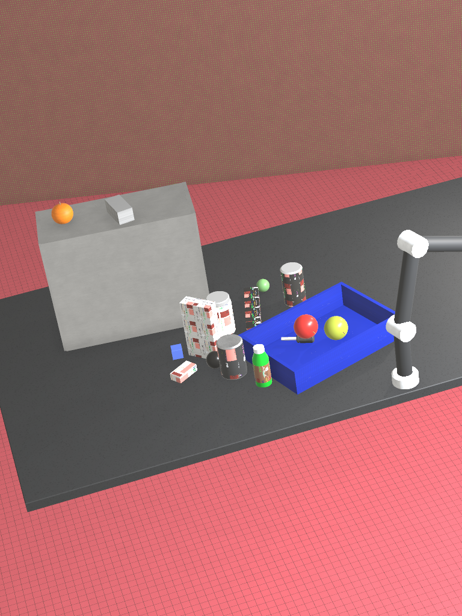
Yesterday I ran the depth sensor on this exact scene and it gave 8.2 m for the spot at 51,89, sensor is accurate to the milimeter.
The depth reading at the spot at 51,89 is 8.2 m.
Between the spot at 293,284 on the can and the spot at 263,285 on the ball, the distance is 0.18 m.
